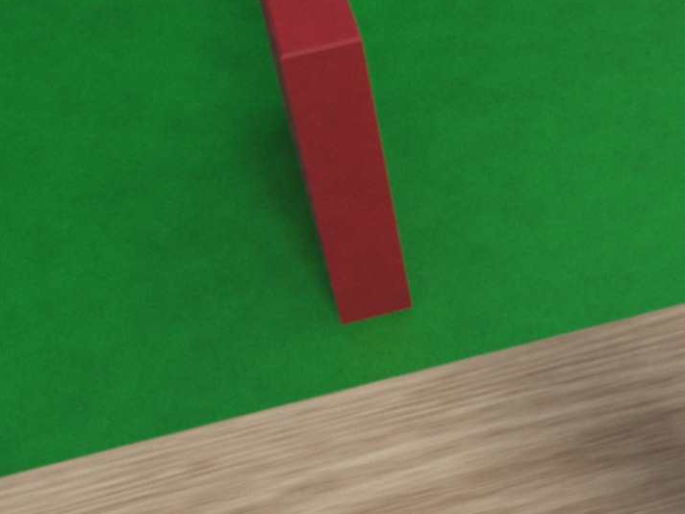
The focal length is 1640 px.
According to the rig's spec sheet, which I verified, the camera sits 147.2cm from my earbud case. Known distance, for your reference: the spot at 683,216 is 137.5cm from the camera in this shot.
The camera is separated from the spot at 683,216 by 137.5cm.
